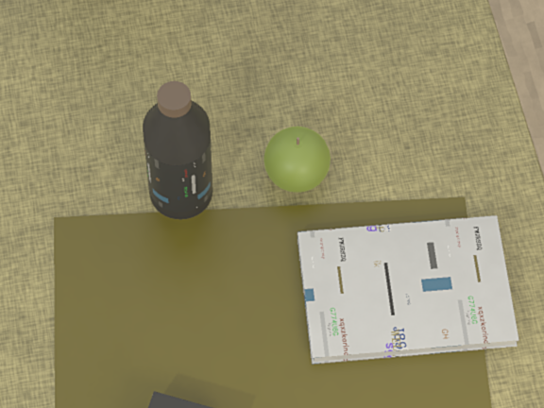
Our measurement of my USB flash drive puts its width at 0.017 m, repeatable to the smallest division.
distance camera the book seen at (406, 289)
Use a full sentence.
The camera is separated from the book seen at (406, 289) by 1.68 m.
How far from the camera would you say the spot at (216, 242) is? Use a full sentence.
The camera depth at the spot at (216, 242) is 1.72 m.
